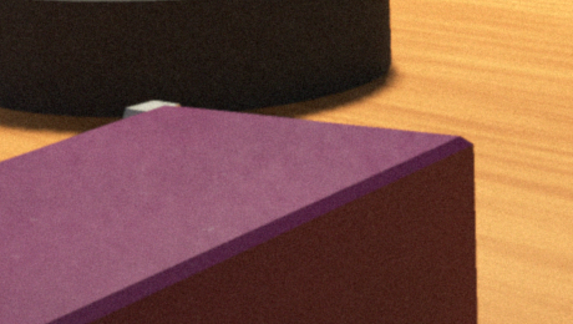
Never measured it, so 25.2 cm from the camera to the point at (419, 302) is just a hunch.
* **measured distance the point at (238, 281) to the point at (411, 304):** 3.9 cm
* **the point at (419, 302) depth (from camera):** 26.3 cm
